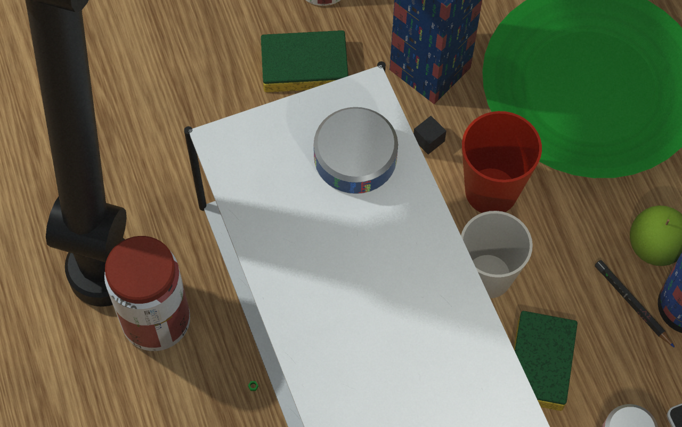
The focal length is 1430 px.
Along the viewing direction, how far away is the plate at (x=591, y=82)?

About 172 cm.

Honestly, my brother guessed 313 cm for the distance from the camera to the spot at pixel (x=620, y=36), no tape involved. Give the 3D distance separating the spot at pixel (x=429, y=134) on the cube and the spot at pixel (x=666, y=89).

I get 30 cm.

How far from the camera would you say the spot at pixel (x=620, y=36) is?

It's 175 cm away.

